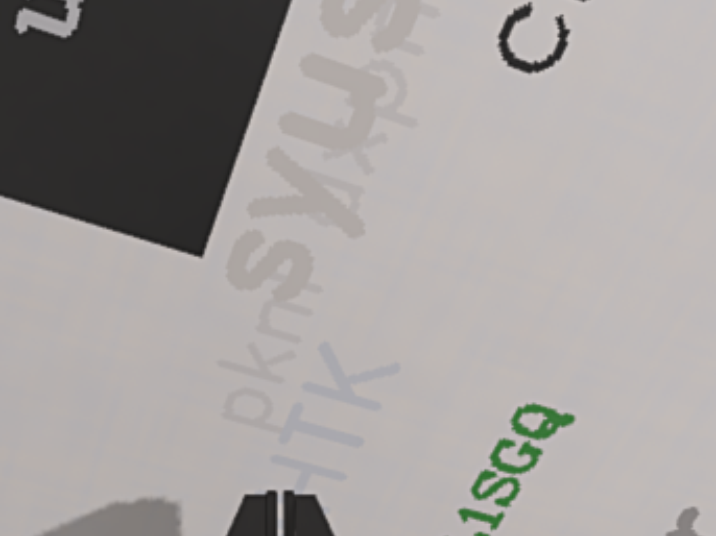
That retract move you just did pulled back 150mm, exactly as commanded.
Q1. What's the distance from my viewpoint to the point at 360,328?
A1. 148mm.

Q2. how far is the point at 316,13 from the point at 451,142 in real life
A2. 30mm.

